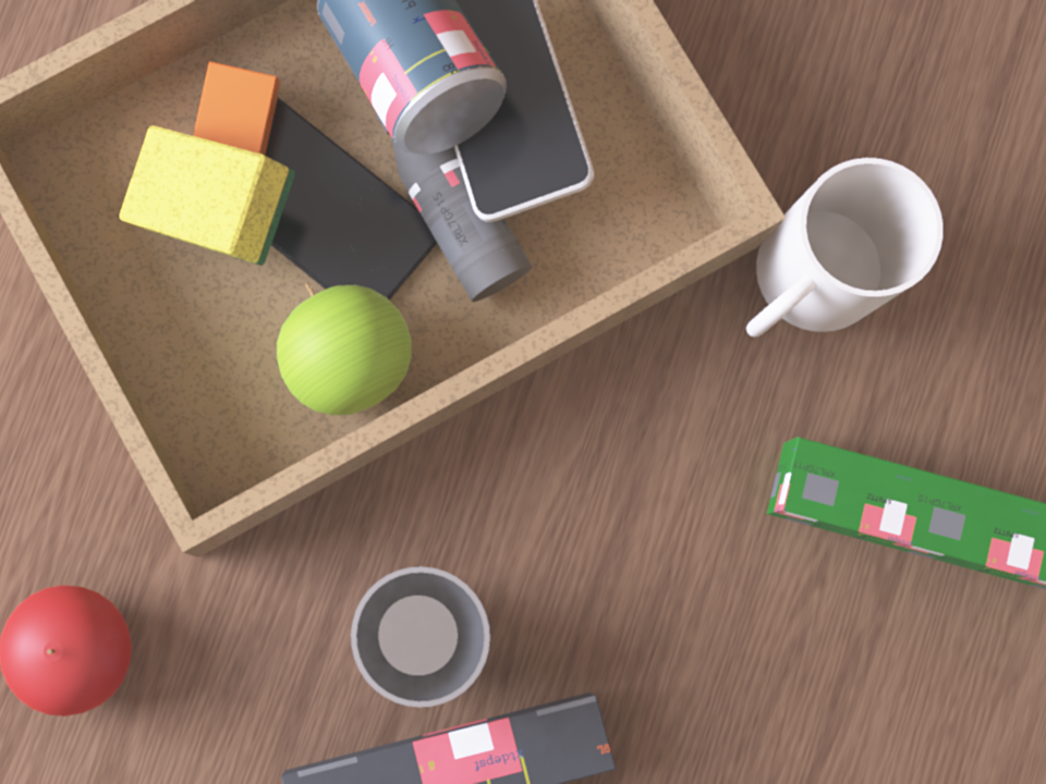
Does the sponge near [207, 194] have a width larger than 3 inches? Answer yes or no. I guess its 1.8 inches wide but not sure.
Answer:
no
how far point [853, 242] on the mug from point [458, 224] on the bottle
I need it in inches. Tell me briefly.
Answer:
~10 inches
